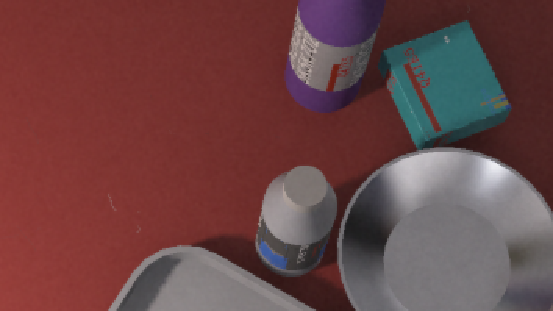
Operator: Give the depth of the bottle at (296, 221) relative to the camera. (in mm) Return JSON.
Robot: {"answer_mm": 1103}
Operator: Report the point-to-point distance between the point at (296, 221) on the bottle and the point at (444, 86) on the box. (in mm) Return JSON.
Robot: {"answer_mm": 197}
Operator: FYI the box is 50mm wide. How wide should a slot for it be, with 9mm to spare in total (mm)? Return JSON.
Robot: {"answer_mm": 59}
